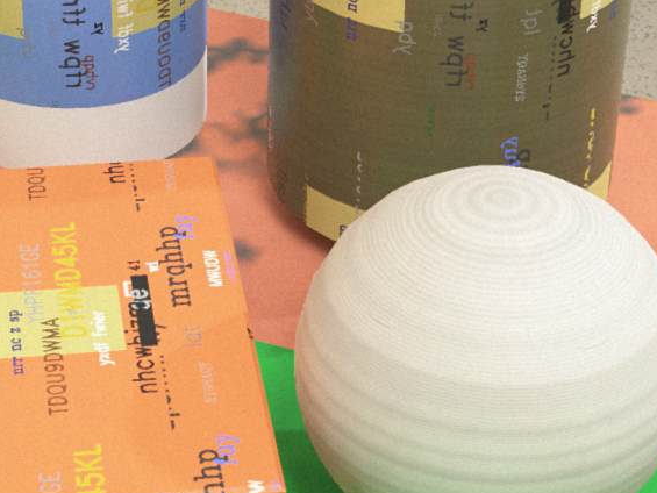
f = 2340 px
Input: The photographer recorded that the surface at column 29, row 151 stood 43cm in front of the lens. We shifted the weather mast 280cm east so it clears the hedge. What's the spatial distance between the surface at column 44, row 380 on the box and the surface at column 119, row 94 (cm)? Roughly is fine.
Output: 10
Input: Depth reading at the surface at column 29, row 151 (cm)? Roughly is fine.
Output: 43
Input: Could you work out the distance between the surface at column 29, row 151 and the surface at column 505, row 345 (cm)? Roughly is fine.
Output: 15
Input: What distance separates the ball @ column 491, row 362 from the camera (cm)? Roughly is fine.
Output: 31
